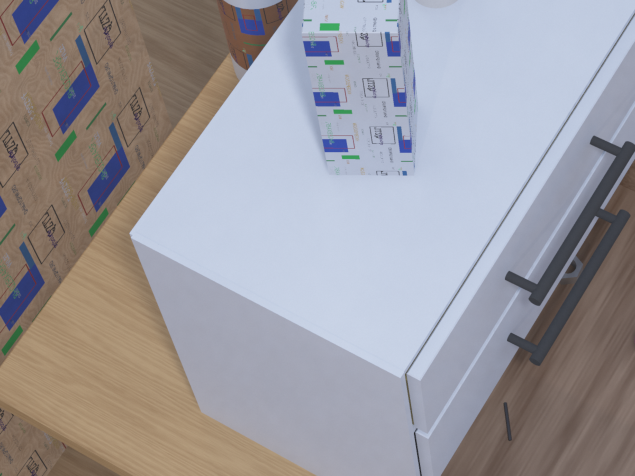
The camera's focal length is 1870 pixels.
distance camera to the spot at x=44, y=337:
183 cm
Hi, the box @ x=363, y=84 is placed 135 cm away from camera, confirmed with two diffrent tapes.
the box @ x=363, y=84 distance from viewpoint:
135 cm
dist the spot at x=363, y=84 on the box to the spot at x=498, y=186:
16 cm
